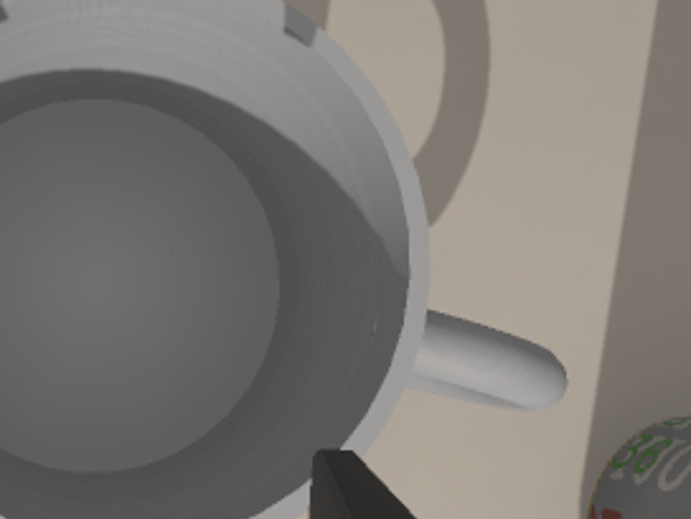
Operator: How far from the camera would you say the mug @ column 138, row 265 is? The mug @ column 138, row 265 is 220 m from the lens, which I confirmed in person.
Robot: That 220 m doesn't fit this picture. I'd estimate 216 mm.
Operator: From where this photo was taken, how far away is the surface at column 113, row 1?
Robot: Roughly 152 mm
